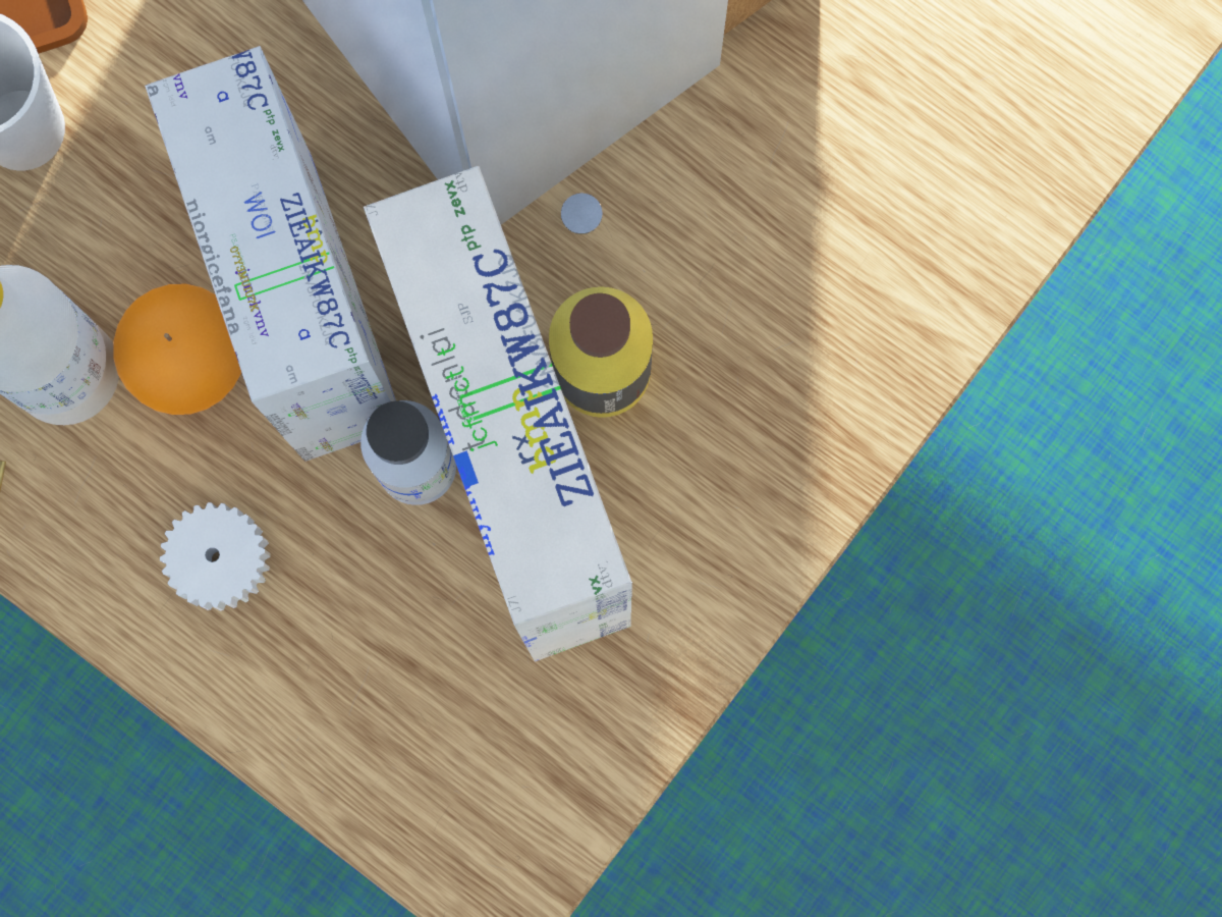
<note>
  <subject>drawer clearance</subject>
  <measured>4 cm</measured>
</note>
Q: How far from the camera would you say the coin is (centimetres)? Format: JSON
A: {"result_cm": 150}
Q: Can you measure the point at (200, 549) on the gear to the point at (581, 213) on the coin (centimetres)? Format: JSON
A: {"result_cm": 27}
